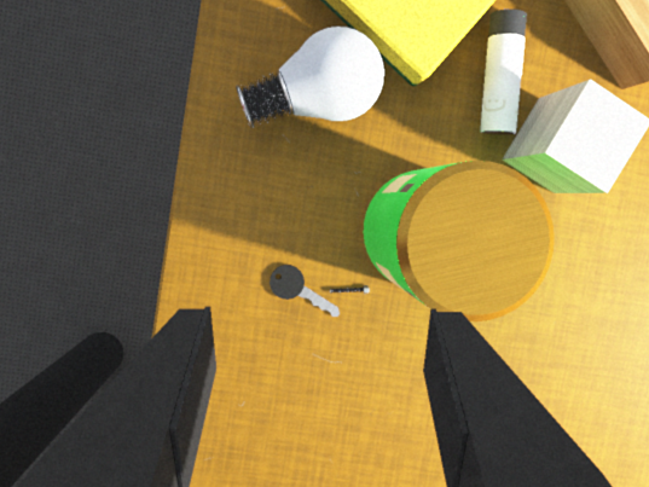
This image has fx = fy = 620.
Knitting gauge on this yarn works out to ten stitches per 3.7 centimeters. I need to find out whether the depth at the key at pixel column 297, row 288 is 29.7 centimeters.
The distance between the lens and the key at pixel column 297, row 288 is 38 centimeters.
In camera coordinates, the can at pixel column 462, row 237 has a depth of 27.7 centimeters.
